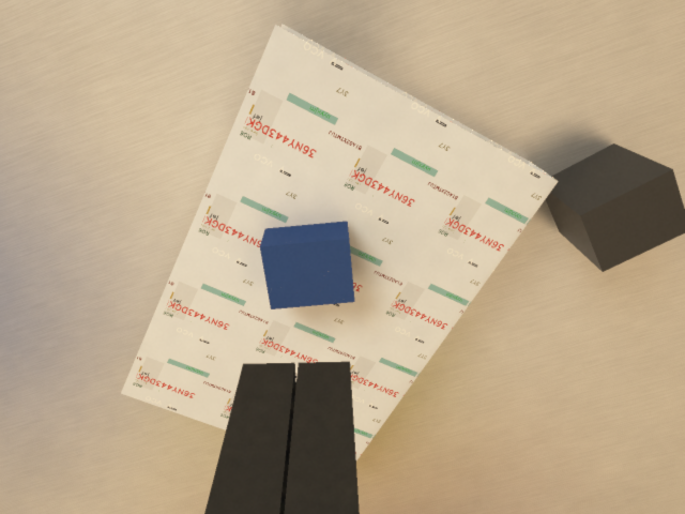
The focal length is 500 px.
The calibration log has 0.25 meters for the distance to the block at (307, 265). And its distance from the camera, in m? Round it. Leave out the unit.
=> 0.25
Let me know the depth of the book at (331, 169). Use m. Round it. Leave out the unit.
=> 0.25
